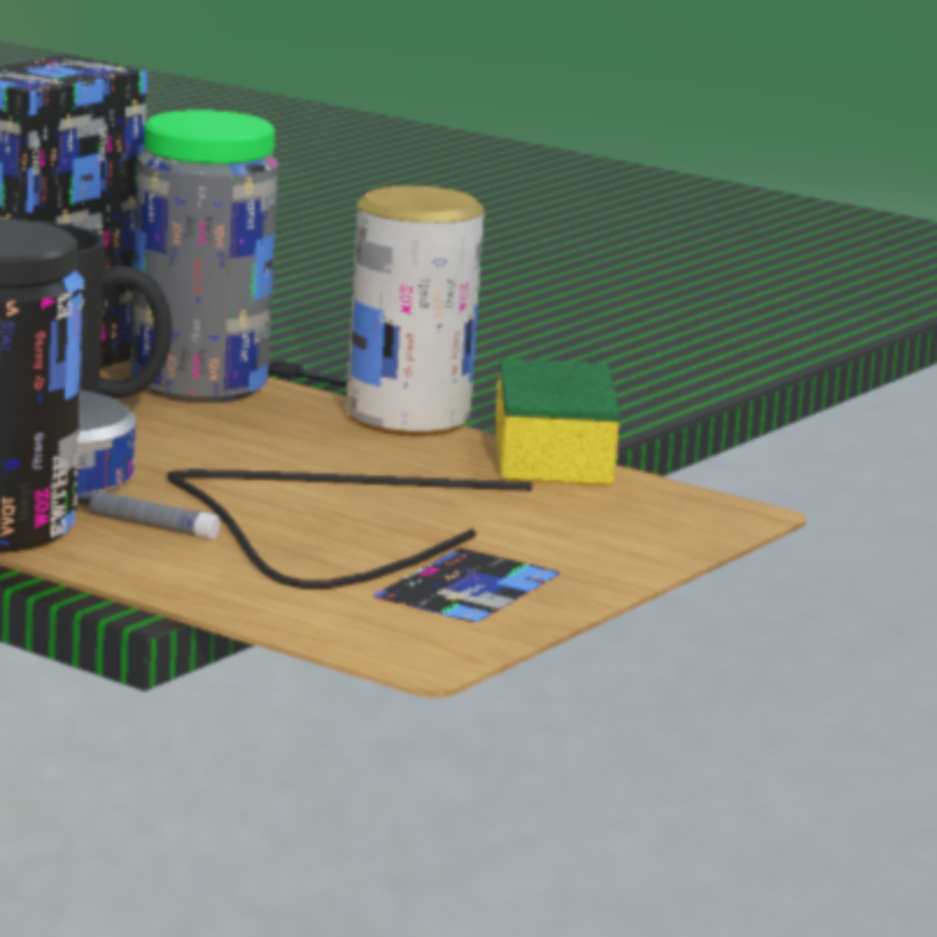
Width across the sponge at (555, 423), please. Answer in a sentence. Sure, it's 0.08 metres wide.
It's 0.08 metres, as stated.
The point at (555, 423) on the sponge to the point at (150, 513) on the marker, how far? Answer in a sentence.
I get 0.3 metres.
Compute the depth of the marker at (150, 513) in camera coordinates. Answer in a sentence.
It's 2.17 metres away.
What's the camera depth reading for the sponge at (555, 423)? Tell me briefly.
2.28 metres from the camera.
